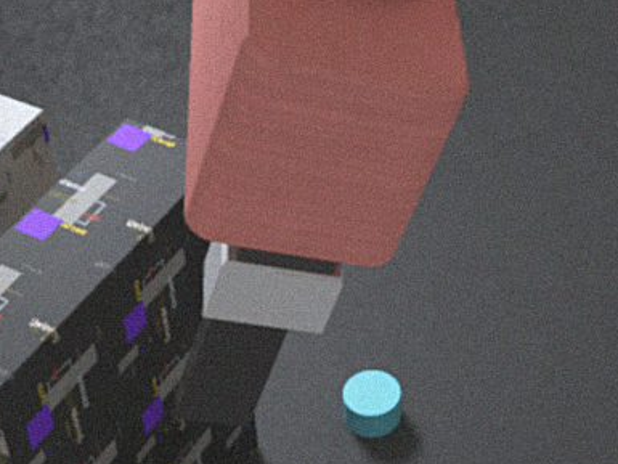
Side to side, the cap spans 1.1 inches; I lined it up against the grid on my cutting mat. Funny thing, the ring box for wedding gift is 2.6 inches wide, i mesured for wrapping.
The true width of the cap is 1.1 inches.
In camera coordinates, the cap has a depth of 30.1 inches.
